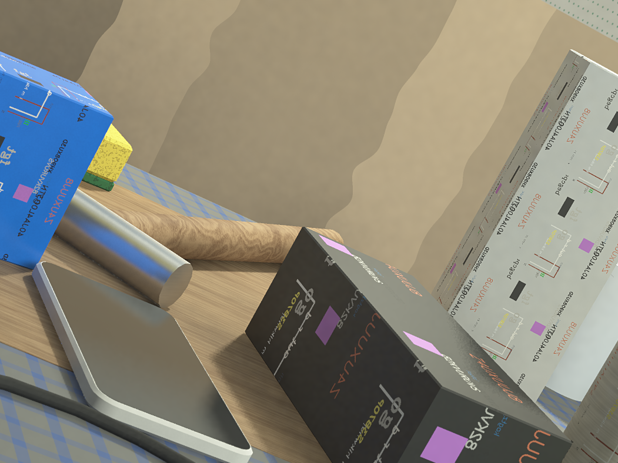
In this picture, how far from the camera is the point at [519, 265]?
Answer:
1008 millimetres
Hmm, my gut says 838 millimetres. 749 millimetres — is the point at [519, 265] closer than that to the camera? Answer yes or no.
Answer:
no
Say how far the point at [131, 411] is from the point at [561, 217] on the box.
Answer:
372 millimetres
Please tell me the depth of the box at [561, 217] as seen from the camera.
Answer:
1003 millimetres
